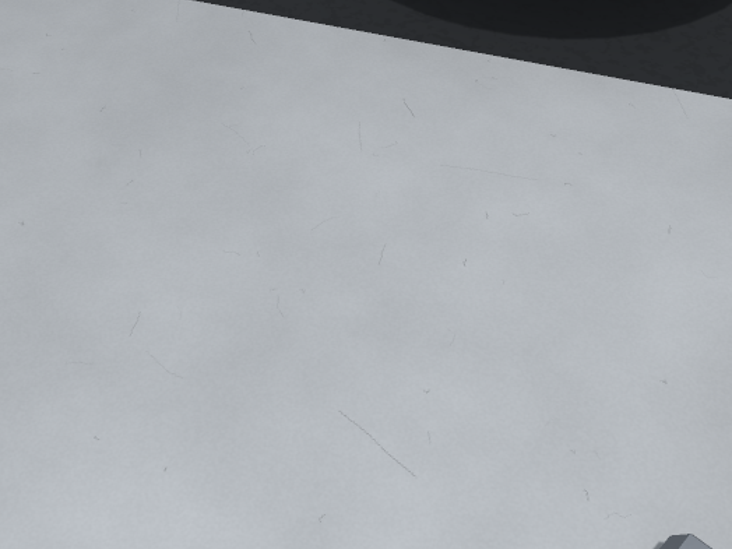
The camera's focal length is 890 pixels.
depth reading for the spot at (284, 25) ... 29 cm.
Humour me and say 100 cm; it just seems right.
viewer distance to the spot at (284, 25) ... 29 cm.
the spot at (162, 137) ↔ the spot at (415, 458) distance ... 12 cm.
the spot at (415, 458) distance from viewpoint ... 18 cm.
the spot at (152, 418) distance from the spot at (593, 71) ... 17 cm.
